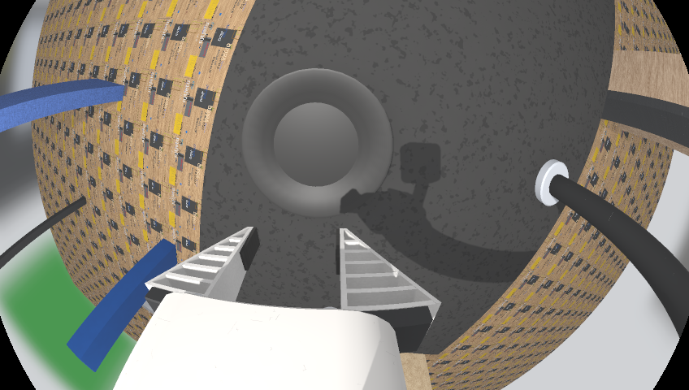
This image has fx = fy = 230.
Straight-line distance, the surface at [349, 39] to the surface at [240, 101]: 0.178 metres.
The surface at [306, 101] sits 0.285 metres from the camera.
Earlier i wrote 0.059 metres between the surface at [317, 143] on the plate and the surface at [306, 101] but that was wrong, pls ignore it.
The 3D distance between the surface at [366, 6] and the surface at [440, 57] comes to 0.125 metres.
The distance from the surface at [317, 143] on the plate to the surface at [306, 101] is 0.061 metres.
